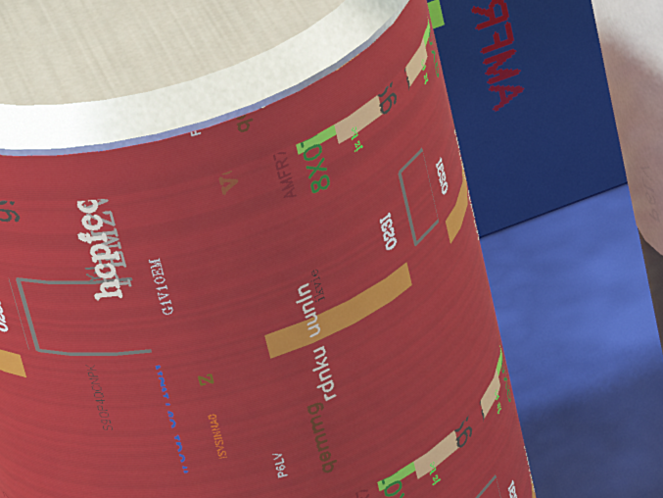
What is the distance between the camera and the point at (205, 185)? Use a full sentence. The point at (205, 185) has a depth from the camera of 517 mm.
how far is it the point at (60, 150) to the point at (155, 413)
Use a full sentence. From the point at (60, 150) to the point at (155, 413) it is 40 mm.
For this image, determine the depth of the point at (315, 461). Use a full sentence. The point at (315, 461) has a depth from the camera of 538 mm.
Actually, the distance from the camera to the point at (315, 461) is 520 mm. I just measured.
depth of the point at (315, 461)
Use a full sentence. The z-distance from the camera to the point at (315, 461) is 520 mm.
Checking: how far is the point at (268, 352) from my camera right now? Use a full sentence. In camera coordinates, the point at (268, 352) has a depth of 511 mm.
